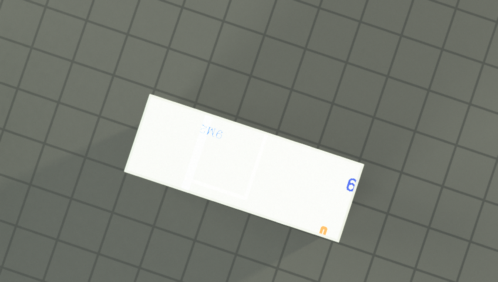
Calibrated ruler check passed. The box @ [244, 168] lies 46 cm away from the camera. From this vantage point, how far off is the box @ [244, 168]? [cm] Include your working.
Depth = 46.0 cm (given)
There's nothing to calculate: the depth is 46.0 cm.
